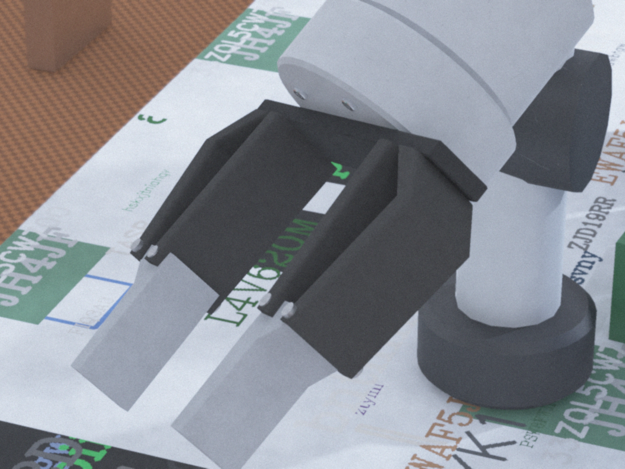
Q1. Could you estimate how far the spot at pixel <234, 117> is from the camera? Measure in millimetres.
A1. 1280 mm

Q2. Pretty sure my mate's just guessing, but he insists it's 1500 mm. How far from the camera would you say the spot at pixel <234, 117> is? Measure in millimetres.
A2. 1280 mm

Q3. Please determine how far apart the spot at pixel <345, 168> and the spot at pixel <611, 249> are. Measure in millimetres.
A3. 157 mm

